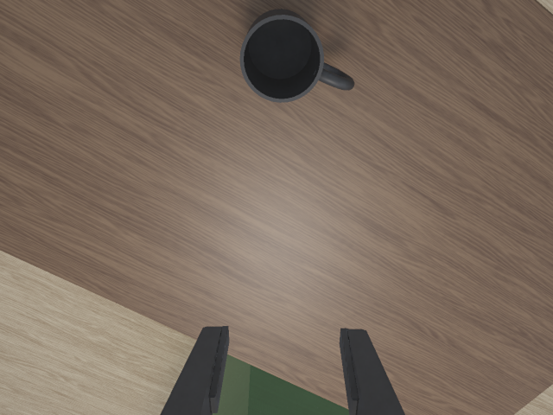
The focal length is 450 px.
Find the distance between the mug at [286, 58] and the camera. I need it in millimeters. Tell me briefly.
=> Looks like 424 mm.
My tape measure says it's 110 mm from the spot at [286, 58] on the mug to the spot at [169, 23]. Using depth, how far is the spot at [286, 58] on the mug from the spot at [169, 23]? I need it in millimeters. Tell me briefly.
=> I get 110 mm.
